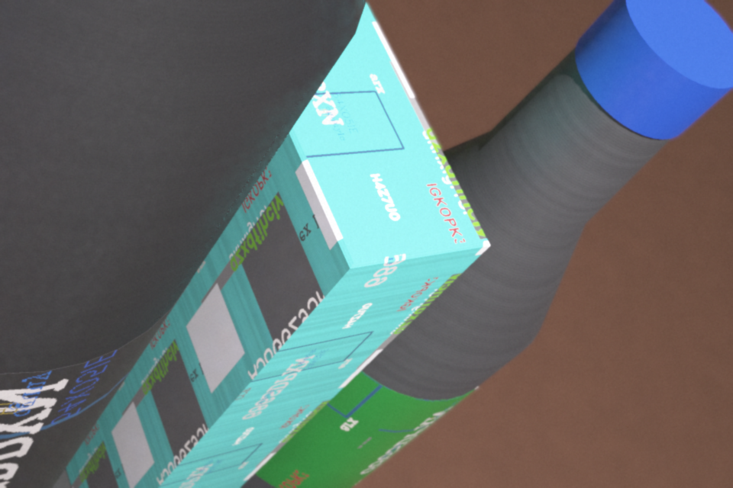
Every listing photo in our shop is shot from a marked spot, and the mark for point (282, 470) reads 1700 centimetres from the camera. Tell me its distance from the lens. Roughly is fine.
It looks closer to 32 centimetres, so I'd double-check that 1700 centimetres.

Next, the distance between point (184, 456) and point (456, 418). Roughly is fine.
136 centimetres.

